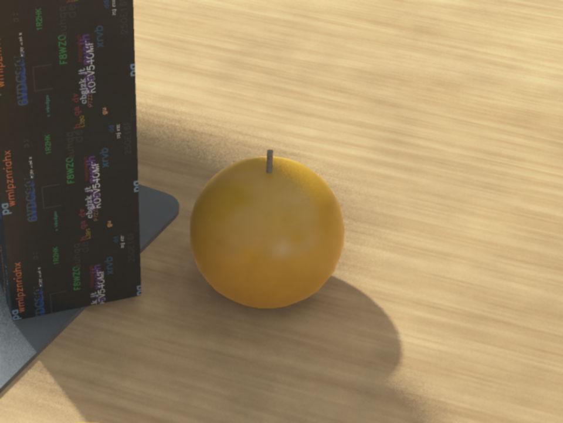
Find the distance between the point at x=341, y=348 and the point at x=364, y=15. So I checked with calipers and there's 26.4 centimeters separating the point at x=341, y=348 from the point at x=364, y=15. 26.4 centimeters
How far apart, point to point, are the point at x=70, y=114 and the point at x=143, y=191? 11.3 centimeters
